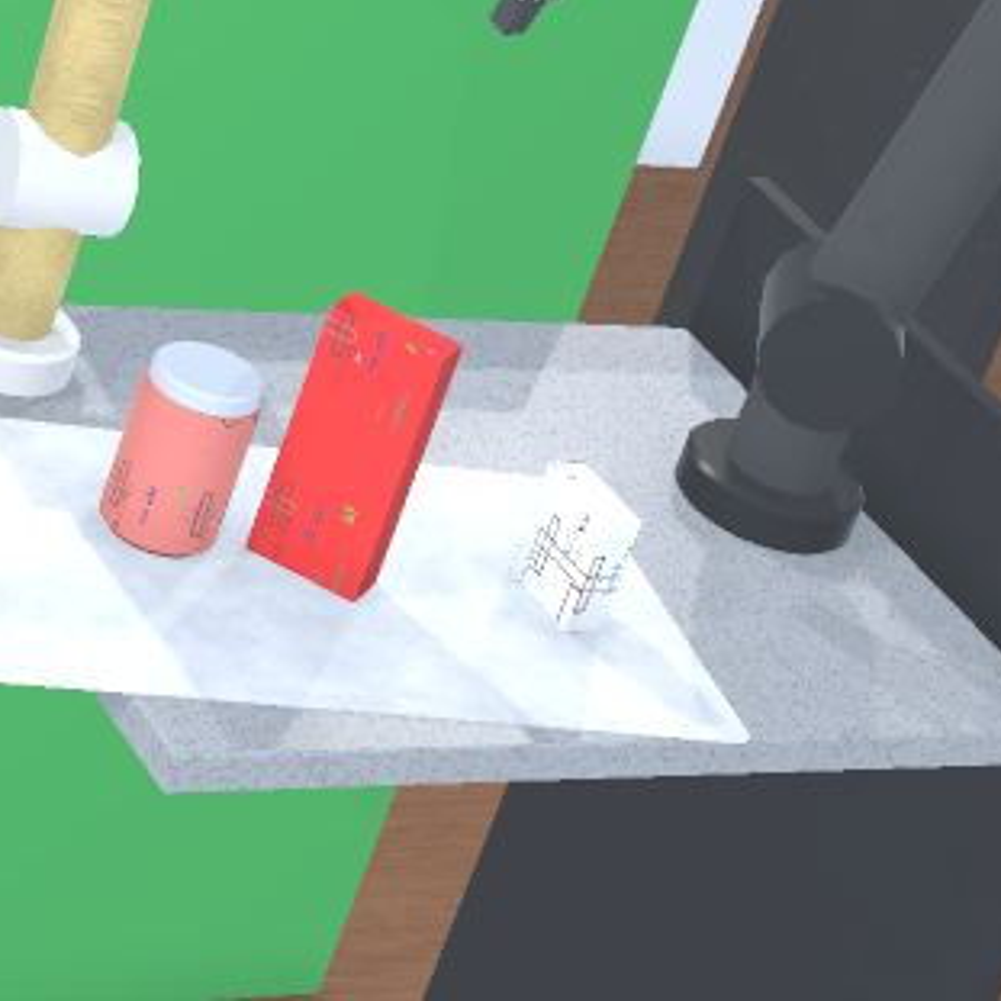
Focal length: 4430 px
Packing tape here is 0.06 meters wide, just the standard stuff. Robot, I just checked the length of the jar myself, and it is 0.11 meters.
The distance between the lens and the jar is 2.24 meters.
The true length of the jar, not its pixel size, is 0.11 meters.
